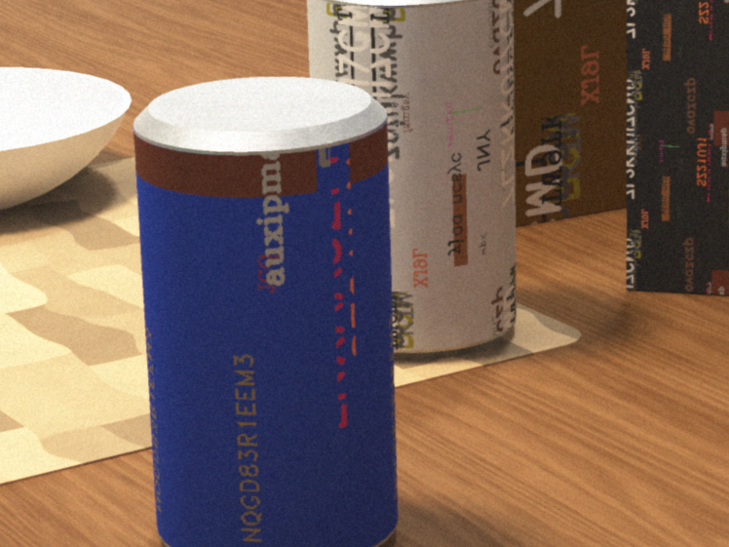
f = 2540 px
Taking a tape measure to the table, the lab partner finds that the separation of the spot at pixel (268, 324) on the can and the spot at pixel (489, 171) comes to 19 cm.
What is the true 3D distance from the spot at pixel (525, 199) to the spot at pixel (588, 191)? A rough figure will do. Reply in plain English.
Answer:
I get 3 cm.
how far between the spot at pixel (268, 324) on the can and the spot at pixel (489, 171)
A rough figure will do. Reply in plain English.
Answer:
It comes to 19 cm.
